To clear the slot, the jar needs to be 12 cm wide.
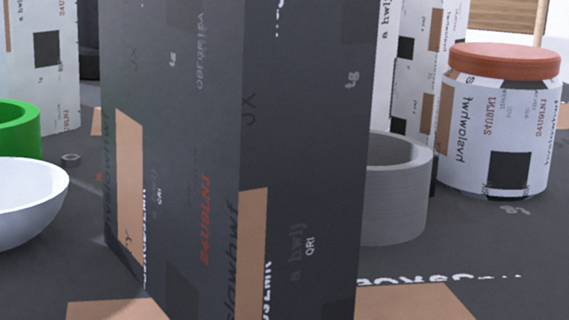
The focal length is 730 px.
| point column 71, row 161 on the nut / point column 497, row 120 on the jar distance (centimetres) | 31.1 |
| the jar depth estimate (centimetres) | 49.7 |
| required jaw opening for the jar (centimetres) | 8.1 |
